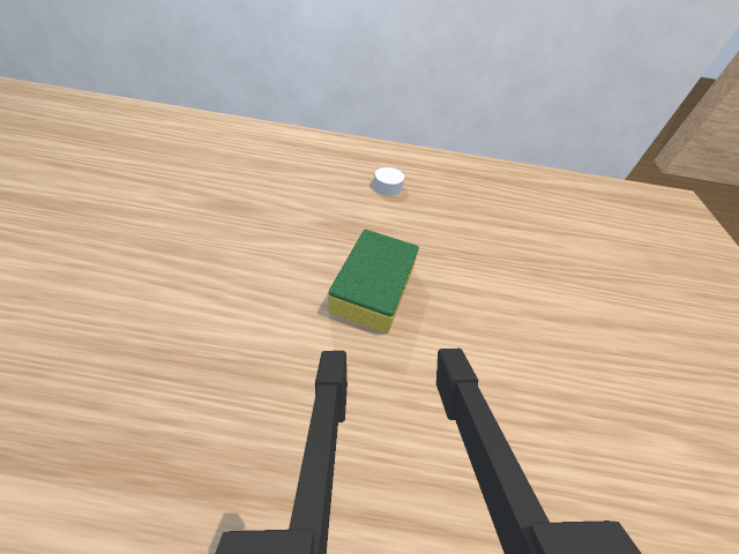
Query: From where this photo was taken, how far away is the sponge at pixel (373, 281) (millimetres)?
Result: 342 millimetres
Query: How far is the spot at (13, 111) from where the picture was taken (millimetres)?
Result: 536 millimetres
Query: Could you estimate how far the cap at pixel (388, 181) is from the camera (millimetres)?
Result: 482 millimetres
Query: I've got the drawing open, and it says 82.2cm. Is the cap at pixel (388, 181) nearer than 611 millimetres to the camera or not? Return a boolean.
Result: False
